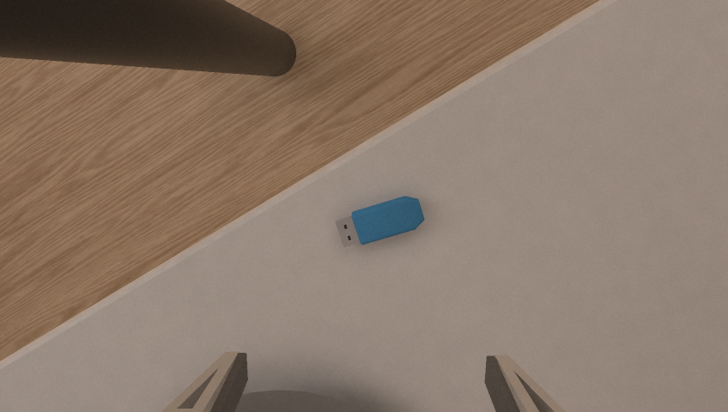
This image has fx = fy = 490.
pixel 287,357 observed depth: 0.274 m.
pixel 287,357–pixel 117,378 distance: 0.099 m.
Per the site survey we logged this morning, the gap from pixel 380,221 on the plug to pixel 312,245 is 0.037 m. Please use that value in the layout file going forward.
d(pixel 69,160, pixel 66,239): 0.168 m.
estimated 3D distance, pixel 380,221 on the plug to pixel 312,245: 0.037 m.
